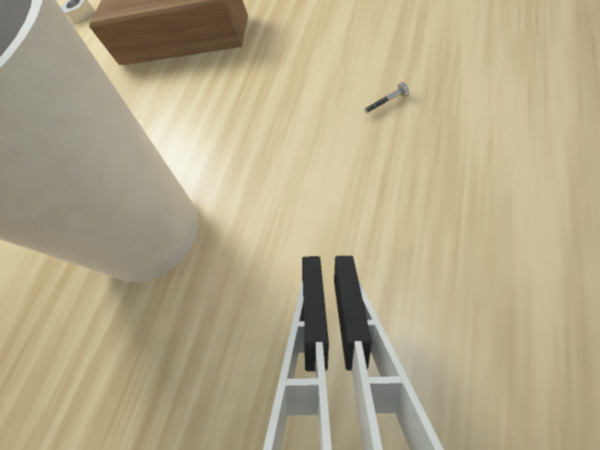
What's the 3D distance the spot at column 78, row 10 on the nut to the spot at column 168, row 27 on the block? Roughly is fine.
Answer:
0.12 meters
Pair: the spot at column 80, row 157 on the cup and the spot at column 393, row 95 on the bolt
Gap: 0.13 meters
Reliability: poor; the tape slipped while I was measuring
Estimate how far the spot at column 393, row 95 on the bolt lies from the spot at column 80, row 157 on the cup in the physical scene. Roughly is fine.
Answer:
0.14 meters
